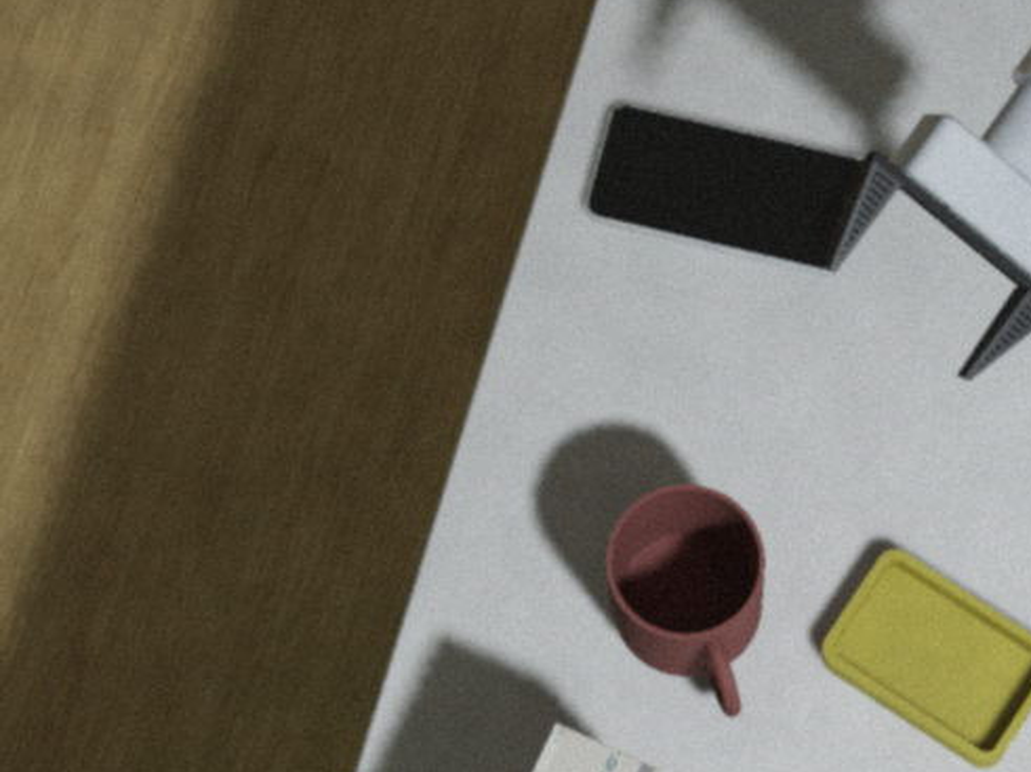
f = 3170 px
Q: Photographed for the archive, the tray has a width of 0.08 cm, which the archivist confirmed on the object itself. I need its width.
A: That 0.08 cm doesn't fit this picture. I'd estimate 0.08 m.
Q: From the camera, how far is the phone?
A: 1.86 m
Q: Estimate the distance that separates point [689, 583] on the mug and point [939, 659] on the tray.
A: 0.15 m
